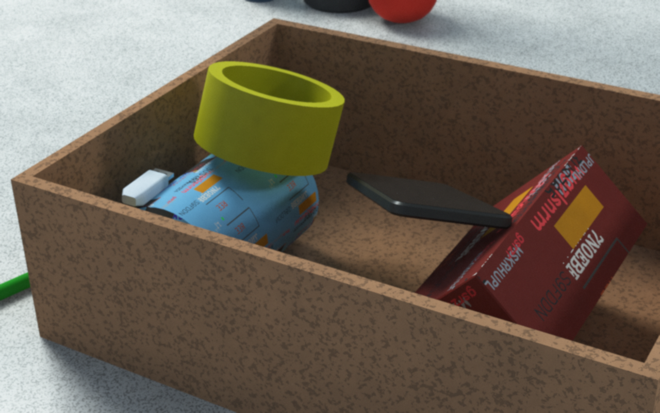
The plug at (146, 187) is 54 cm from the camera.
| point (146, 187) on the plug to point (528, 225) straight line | 18.1 cm |
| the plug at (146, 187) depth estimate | 54 cm |
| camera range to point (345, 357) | 45.3 cm |
